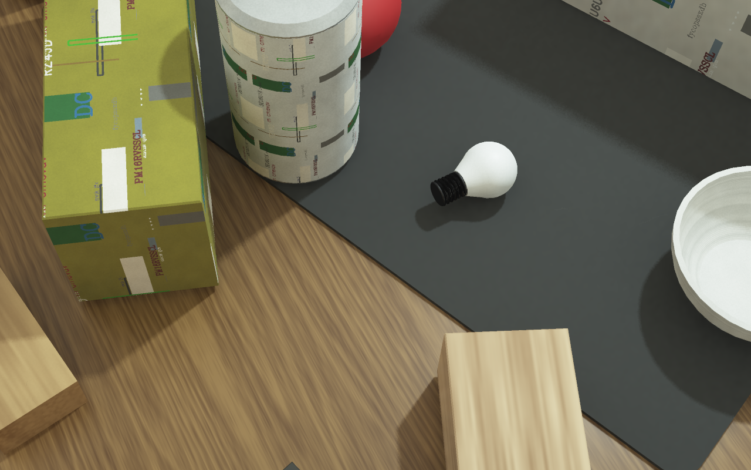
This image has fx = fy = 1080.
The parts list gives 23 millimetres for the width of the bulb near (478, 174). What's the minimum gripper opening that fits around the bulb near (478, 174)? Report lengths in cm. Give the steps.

Real span ~ 2.3 cm (your figure)
So the width is 2.3 cm.
